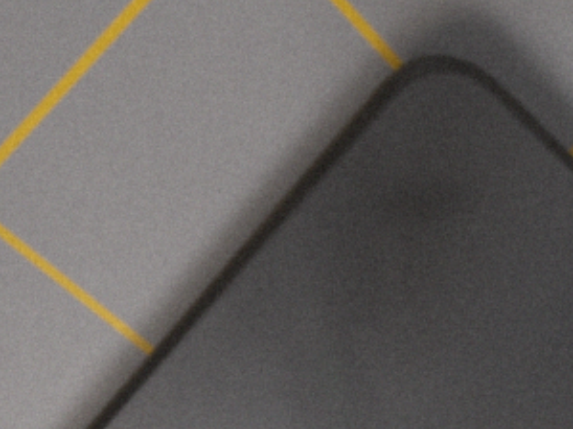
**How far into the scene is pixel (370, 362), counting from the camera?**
119 millimetres

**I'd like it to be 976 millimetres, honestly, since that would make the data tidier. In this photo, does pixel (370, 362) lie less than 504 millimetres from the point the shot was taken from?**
yep

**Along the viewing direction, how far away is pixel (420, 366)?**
118 millimetres

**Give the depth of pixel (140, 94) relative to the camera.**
118 millimetres

